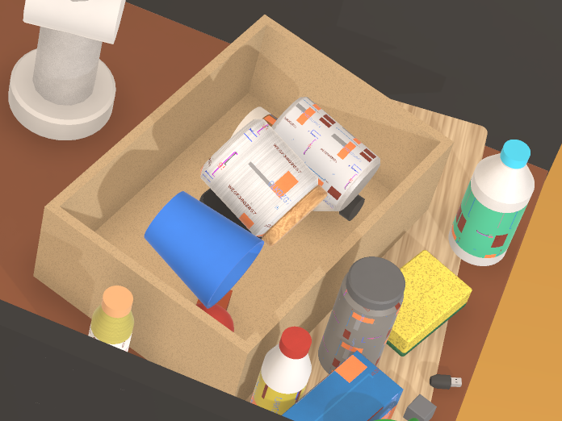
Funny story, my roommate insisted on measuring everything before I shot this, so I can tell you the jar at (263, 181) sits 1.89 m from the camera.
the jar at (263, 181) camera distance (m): 1.89
